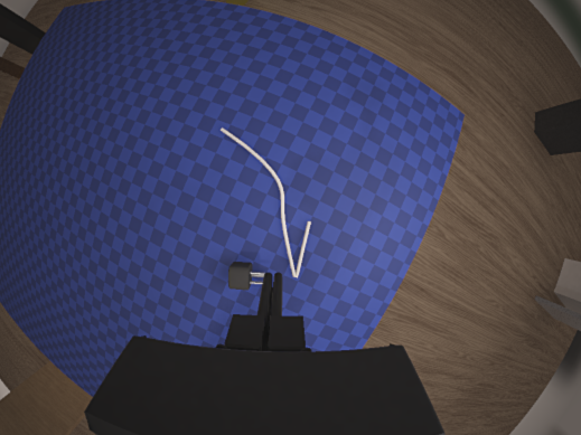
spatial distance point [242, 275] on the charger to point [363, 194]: 0.19 m
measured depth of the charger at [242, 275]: 0.27 m
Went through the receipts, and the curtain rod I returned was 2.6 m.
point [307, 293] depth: 0.31 m
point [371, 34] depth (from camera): 1.09 m
